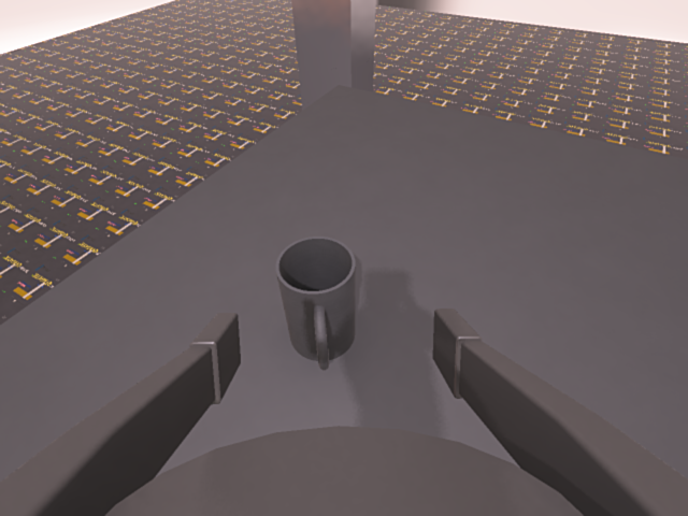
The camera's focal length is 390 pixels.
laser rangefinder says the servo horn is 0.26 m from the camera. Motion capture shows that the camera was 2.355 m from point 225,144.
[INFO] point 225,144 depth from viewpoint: 2.355 m.
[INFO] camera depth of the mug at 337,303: 0.366 m.
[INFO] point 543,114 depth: 2.541 m.
